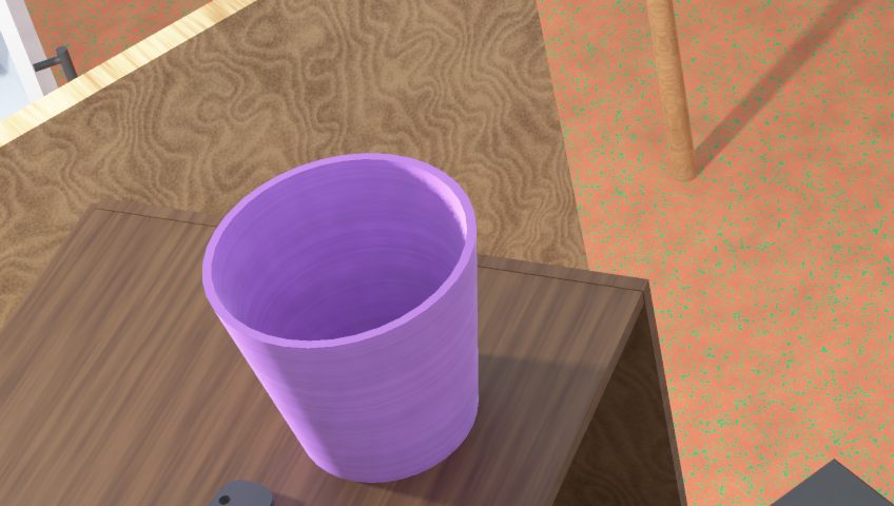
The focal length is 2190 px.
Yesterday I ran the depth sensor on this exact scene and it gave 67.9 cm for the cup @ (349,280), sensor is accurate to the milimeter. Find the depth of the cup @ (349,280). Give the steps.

Distance from the camera = 67.9 cm (your figure)
There's nothing to calculate: the depth is 67.9 cm.
